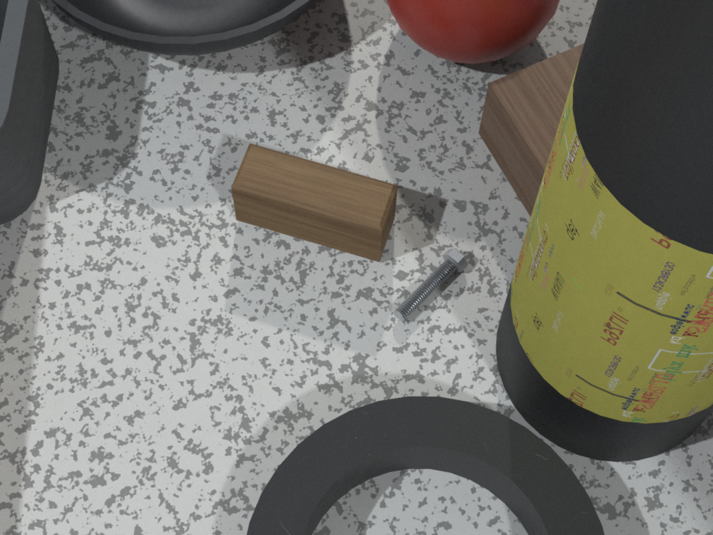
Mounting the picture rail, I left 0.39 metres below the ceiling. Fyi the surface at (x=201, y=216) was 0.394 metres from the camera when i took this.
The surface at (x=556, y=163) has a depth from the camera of 0.272 metres.
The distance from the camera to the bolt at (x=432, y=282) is 0.379 metres.
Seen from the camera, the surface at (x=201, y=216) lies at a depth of 0.394 metres.
